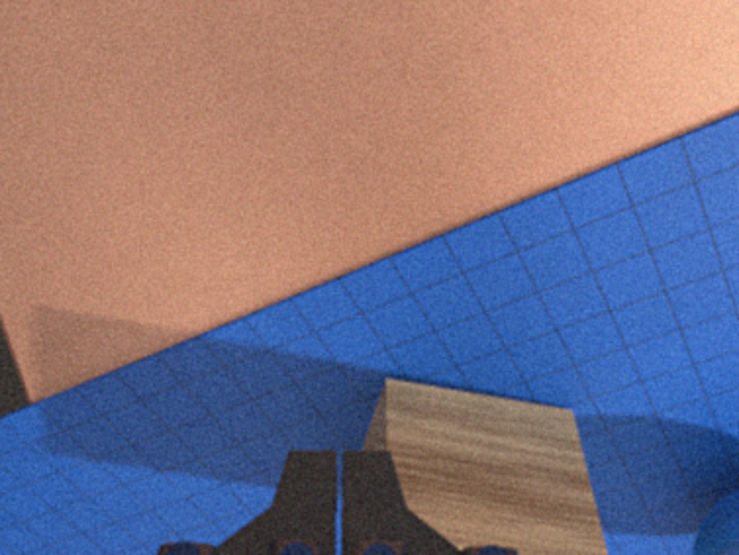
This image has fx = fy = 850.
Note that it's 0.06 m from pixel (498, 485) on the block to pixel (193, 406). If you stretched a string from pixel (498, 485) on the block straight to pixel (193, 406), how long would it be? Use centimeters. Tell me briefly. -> According to the information above, 6 cm.
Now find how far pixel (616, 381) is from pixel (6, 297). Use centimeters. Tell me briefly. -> 11.1 cm
